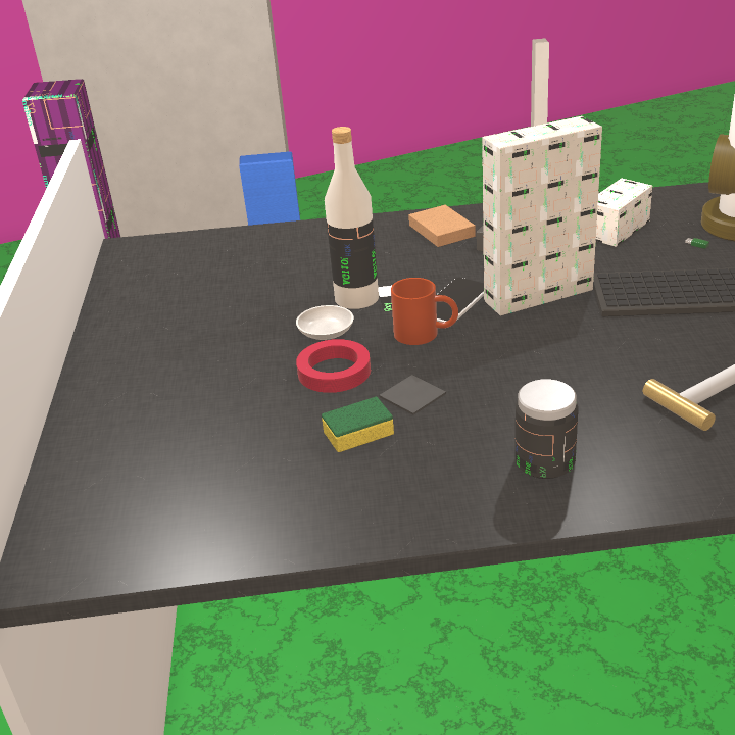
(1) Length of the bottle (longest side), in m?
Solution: I'd say 0.31 meters.
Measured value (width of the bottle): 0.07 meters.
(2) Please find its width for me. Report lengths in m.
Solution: 0.07 meters wide.
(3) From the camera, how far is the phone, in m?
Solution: The depth is 1.62 meters.
